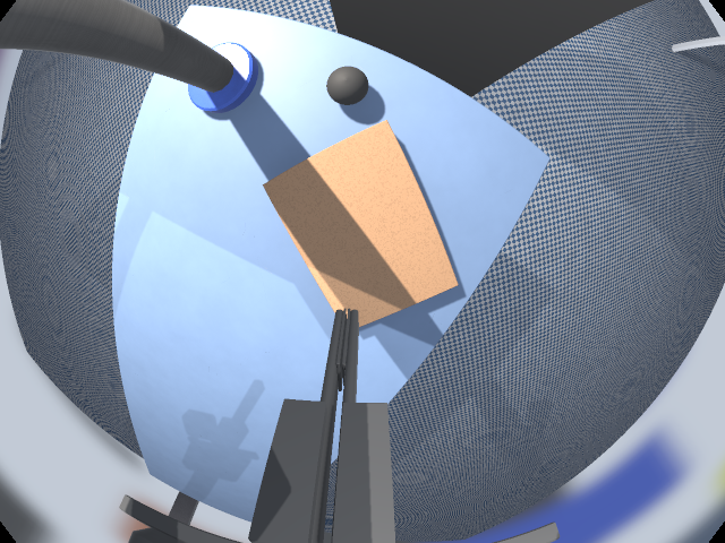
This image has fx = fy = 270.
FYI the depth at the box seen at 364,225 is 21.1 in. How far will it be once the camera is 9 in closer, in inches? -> Going by the figure you gave, it's 12.1 in.
